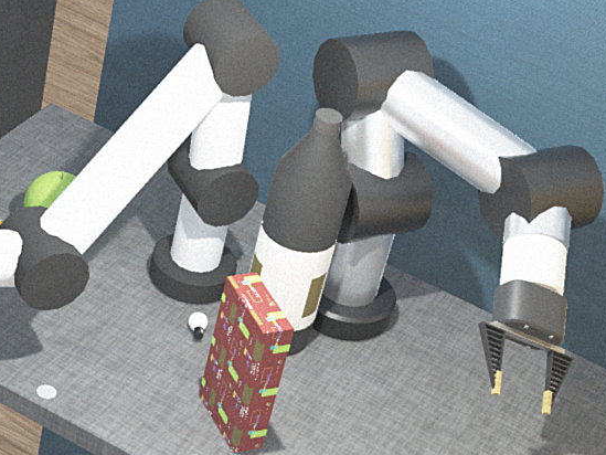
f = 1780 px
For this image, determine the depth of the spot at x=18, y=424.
Roughly 10.3 ft.

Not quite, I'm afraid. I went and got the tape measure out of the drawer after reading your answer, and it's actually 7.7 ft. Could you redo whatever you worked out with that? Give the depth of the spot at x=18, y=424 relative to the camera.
You said it's 7.7 ft.

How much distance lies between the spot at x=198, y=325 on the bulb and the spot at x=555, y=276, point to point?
Straight line: 1 ft.

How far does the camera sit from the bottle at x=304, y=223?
4.8 ft from the camera.

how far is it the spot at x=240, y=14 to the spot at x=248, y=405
It comes to 1 ft.

